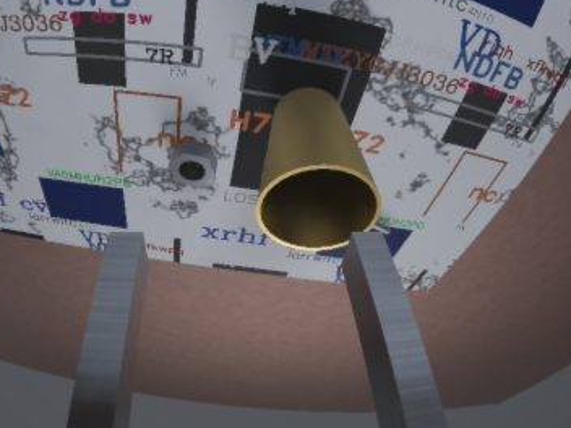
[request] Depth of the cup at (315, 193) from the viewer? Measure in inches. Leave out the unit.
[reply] 12.6
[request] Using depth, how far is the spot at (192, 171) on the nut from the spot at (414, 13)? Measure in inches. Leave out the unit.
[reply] 9.6
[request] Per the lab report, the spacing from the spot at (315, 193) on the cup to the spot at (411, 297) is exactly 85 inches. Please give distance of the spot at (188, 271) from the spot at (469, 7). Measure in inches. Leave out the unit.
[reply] 76.7
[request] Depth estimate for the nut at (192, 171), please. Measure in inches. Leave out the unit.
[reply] 14.6
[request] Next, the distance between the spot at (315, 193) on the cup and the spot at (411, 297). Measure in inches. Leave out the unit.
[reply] 85
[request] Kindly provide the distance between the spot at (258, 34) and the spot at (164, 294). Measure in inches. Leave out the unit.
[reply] 84.7
